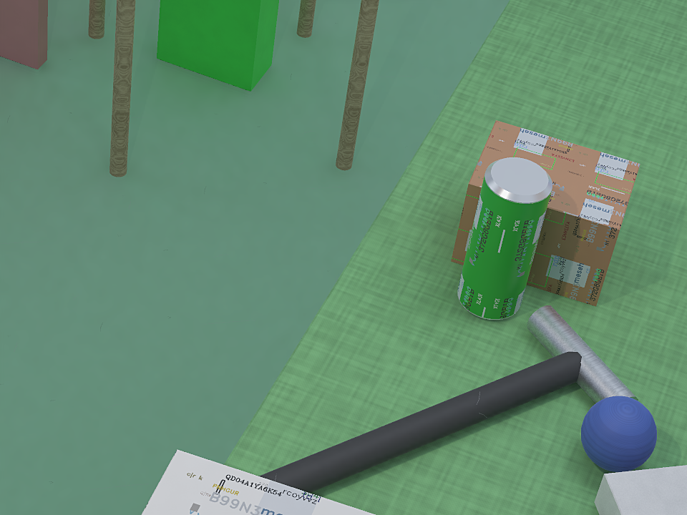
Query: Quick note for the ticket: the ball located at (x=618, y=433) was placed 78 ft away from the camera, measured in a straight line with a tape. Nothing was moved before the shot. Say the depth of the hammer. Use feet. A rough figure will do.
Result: 4 ft
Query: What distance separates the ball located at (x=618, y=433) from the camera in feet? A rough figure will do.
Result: That 78 ft doesn't fit this picture. I'd estimate 4 ft.
